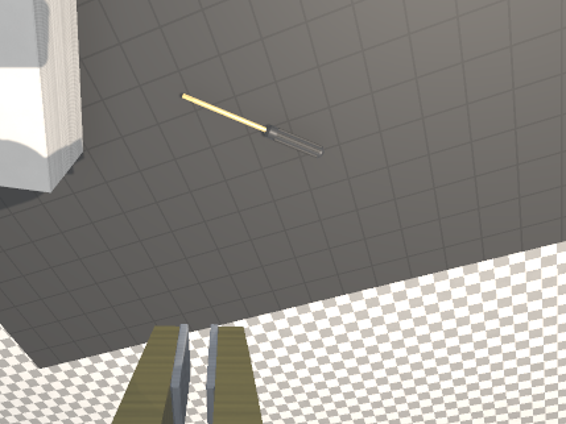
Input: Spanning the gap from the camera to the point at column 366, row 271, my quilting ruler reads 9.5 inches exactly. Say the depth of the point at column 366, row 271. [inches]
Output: 9.5 inches
